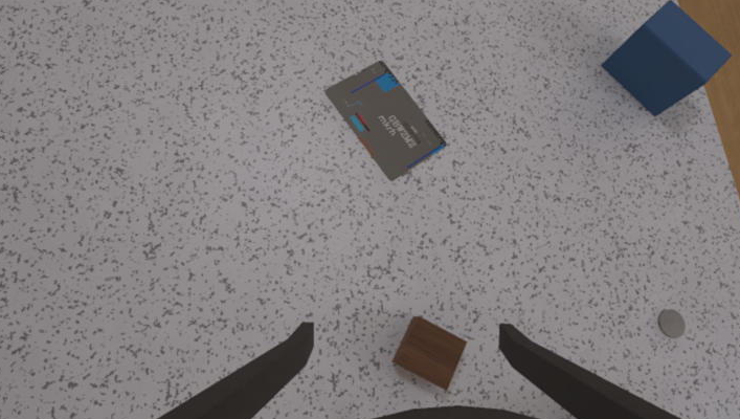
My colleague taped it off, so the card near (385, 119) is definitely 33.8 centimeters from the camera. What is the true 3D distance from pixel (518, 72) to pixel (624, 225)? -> Roughly 16.7 centimeters
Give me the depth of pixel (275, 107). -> Roughly 33.2 centimeters
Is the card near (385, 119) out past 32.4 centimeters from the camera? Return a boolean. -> True
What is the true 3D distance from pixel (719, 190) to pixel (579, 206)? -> Roughly 14.5 centimeters
